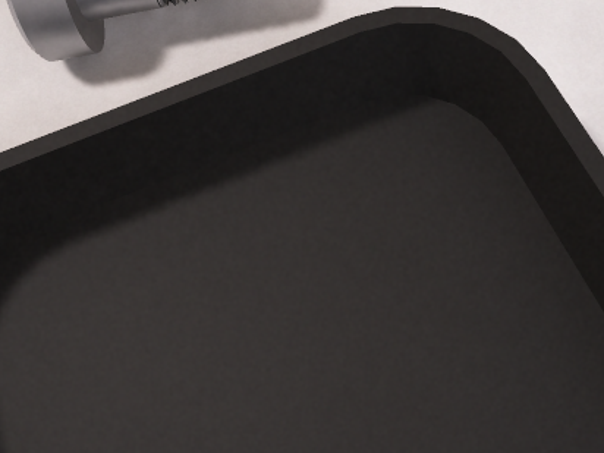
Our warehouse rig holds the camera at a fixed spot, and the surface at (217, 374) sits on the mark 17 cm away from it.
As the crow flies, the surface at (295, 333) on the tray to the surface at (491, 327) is 4.9 cm.
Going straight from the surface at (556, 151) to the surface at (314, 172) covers 6.5 cm.
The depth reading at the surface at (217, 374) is 17 cm.
